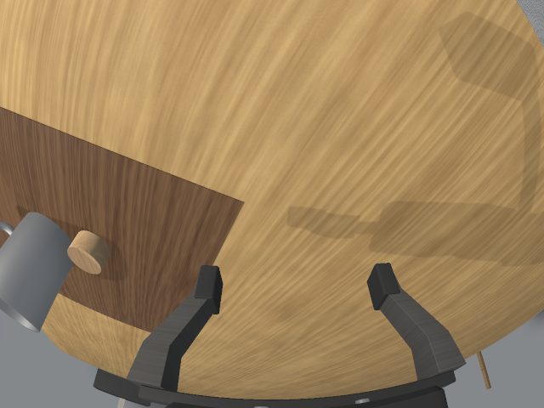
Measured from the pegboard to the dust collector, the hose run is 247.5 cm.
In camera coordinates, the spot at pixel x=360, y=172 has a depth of 15.3 cm.
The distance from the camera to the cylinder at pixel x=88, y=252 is 18.4 cm.
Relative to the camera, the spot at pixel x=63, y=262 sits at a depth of 19.2 cm.
